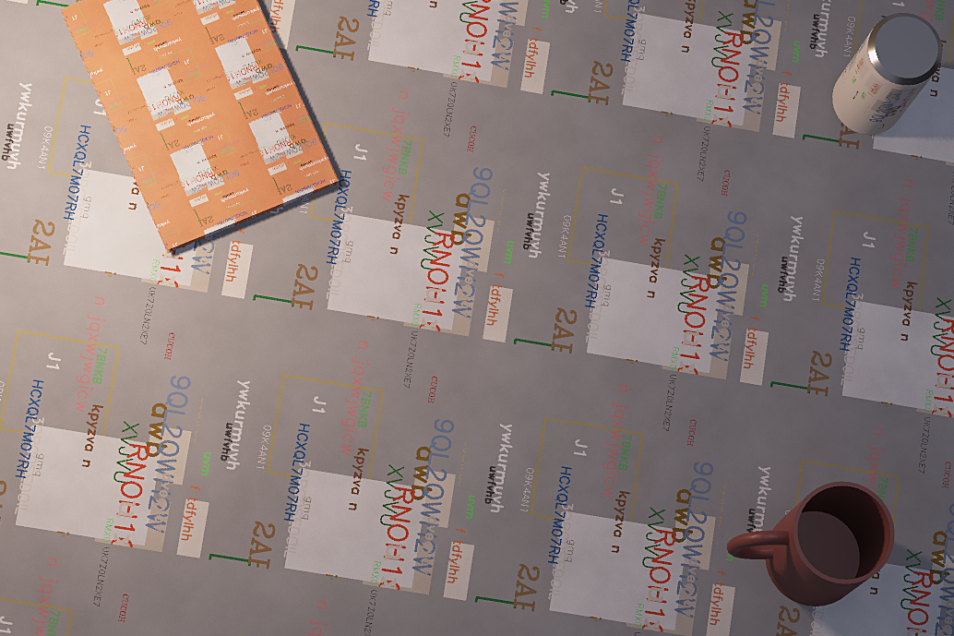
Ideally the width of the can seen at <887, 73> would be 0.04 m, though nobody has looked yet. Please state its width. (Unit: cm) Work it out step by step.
Depth: about 244.0 cm
Endpoints: (857, 52), (916, 96)
Span in the image = sqrt((916 - 857)^2 + (96 - 52)^2) = 74 px
Focal length: about 3480 px
Actual span = depth * span in the image / focal length = 244.0 * 74 / 3480 = 5.2 cm
